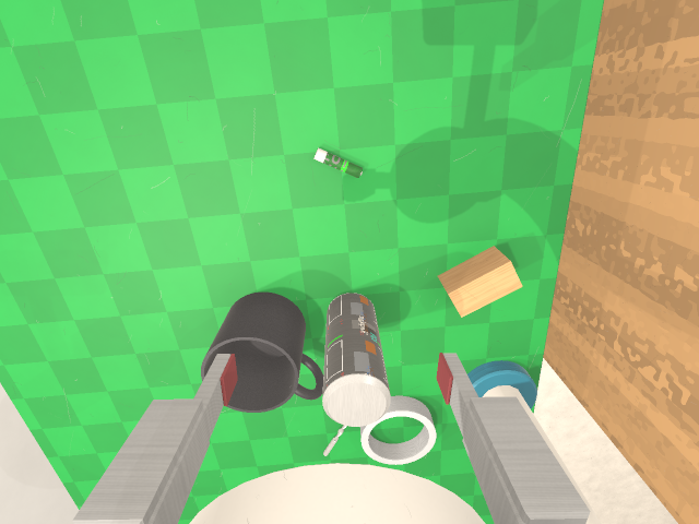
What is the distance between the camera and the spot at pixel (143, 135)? 315 mm
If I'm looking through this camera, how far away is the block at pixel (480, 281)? 339 mm
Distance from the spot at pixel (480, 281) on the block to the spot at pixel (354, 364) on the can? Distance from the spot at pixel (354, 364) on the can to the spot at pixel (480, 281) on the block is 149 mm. 149 mm
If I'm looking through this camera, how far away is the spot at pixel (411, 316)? 399 mm
